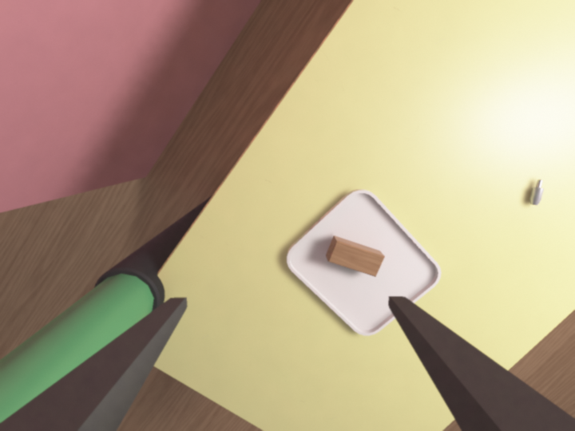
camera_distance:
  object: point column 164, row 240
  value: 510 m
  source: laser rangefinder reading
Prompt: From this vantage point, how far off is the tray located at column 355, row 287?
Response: 419 mm

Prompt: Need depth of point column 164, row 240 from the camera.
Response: About 506 mm, going by the photo. Is 510 m a typo?

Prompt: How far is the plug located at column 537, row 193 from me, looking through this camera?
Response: 382 mm

